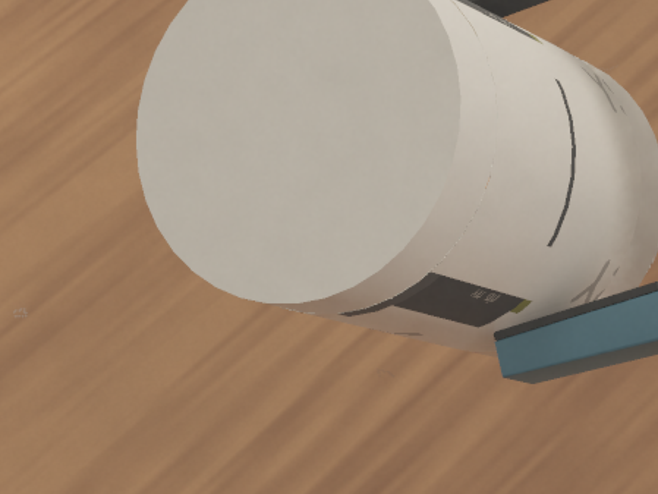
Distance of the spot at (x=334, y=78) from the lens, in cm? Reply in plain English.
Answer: The distance from the camera to the spot at (x=334, y=78) is 45 centimeters.
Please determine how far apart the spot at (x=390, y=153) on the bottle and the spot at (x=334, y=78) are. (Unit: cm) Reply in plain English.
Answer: The Euclidean distance from the spot at (x=390, y=153) on the bottle to the spot at (x=334, y=78) measures 1.8 centimeters.
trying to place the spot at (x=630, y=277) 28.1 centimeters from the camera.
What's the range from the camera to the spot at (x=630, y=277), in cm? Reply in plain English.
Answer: Seen from the camera, the spot at (x=630, y=277) lies at a depth of 51.8 centimeters.
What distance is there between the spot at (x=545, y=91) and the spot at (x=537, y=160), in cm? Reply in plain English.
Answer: A string stretched from the spot at (x=545, y=91) to the spot at (x=537, y=160) would measure 1.6 centimeters.
